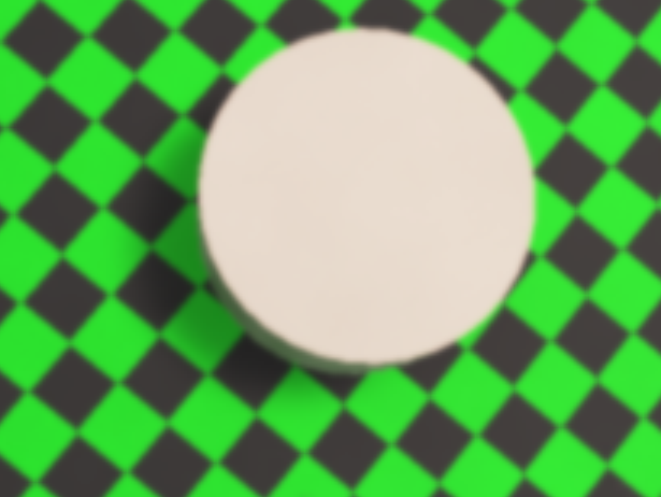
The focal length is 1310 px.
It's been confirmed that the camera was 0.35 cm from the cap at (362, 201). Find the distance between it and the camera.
0.35 cm can't be right. It looks like about 19.9 cm.
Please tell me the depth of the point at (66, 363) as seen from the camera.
It's 21.5 cm away.
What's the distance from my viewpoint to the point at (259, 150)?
Estimated at 19.9 cm.
